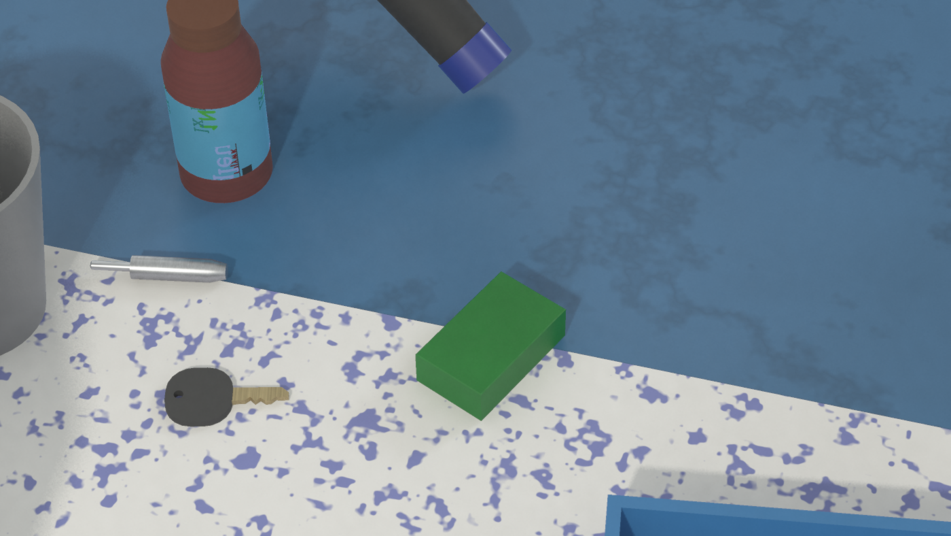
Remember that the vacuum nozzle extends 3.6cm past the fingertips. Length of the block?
6cm
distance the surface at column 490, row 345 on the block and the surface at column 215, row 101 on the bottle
15.8cm
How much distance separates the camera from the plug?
88.5cm
